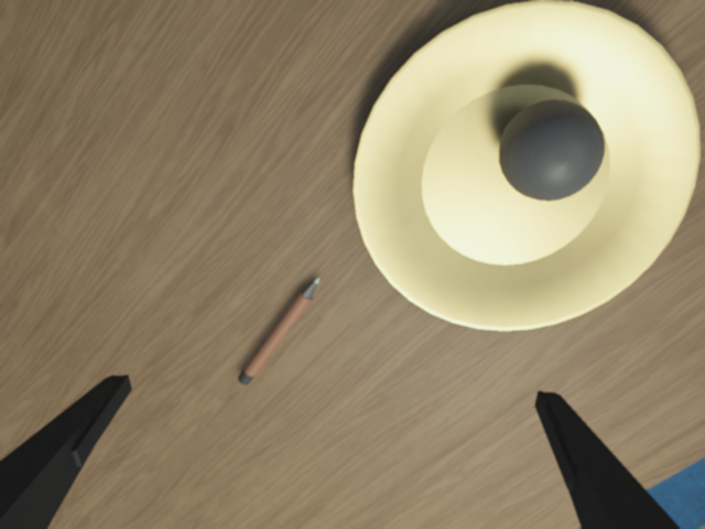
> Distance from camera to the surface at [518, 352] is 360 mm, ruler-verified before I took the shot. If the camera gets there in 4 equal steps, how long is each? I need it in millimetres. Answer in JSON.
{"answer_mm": 90}
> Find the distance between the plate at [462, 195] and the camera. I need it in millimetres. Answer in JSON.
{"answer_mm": 310}
